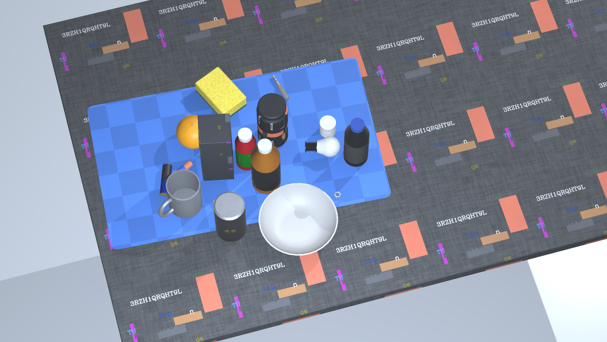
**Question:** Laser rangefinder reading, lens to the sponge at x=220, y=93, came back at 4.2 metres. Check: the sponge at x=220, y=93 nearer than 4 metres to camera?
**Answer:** no

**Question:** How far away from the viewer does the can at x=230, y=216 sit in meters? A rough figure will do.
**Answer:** approx. 4 metres

